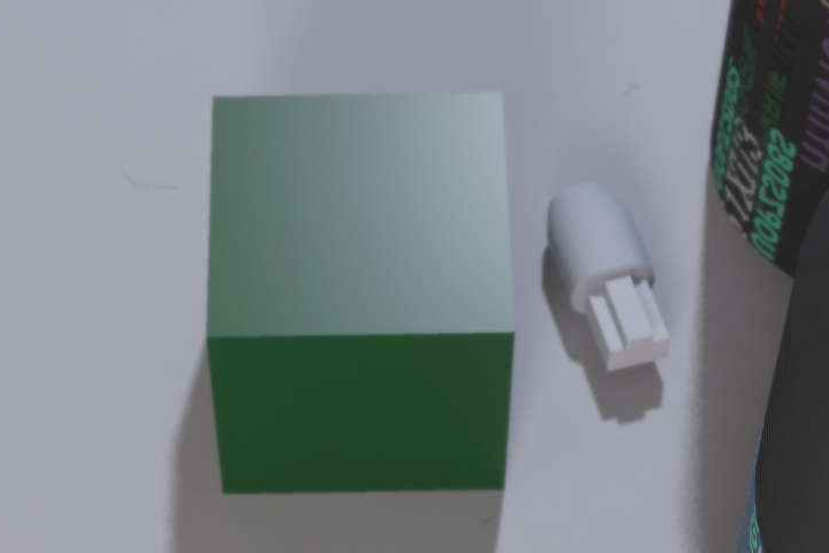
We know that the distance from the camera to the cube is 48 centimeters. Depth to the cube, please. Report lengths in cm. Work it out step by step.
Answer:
Depth: about 48.0 cm, as given
No estimate is needed, so the answer is 48.0 cm.
